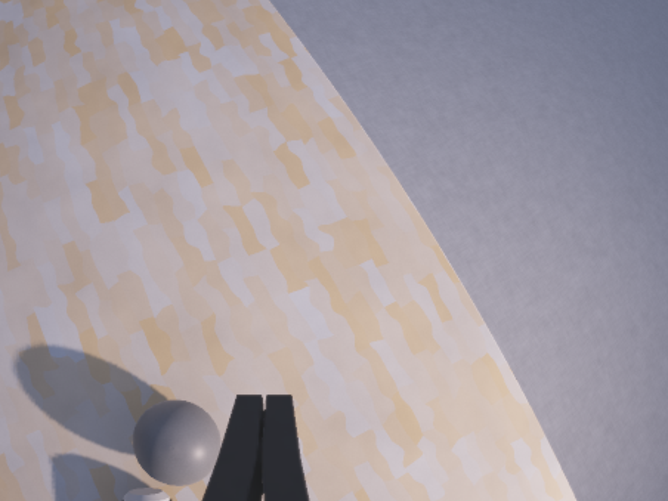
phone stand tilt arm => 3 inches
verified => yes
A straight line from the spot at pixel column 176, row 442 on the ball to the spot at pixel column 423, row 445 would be 5.4 inches long.
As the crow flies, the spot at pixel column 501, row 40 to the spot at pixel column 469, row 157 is 28.8 inches.
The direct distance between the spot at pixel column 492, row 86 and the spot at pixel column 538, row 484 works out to 66 inches.
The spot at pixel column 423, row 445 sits 9.2 inches from the camera.
